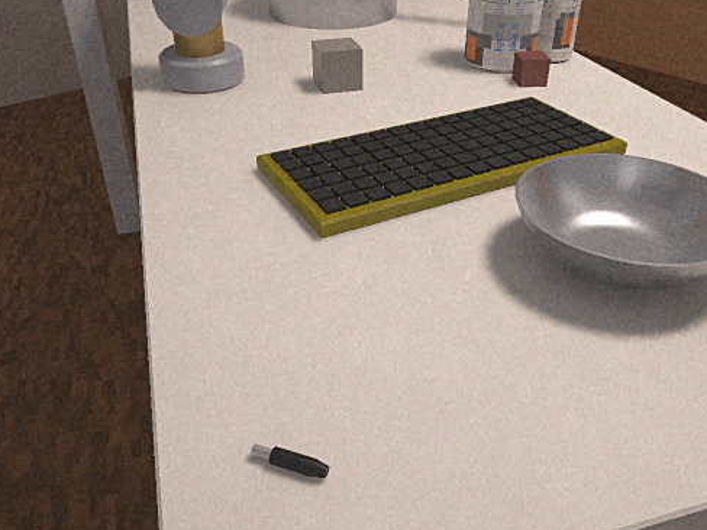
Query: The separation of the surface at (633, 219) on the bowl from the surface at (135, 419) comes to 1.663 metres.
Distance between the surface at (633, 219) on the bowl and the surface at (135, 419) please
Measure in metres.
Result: 1.663 metres, as you mentioned.
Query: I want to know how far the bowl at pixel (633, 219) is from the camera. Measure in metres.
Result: Depth: 0.591 metres.
